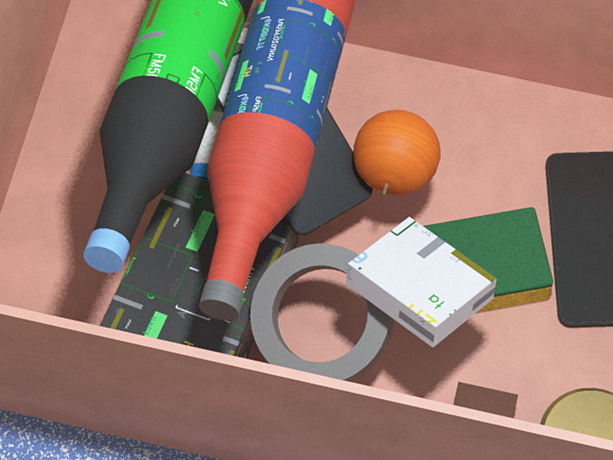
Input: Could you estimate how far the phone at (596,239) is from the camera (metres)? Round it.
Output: 1.8
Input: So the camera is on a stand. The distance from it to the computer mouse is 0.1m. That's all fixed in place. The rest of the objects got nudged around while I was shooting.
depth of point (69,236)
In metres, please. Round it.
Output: 1.9
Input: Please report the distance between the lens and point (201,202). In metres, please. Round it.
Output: 1.8
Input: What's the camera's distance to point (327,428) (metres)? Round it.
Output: 1.7
